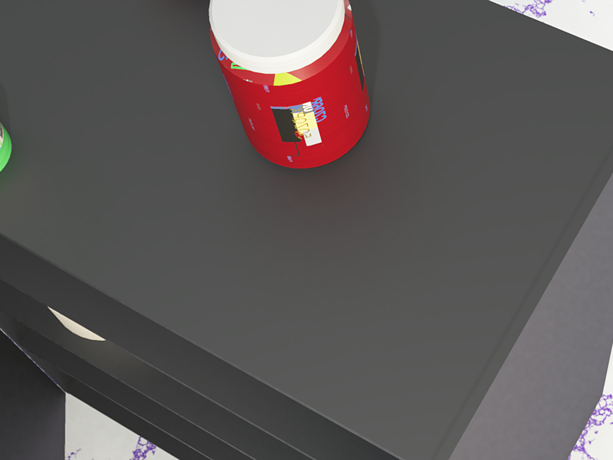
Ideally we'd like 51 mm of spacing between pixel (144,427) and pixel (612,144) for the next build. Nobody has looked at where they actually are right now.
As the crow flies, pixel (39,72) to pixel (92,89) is 41 mm.
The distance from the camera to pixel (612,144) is 764 mm.
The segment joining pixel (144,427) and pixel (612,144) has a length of 768 mm.
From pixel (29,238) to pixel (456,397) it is 282 mm.
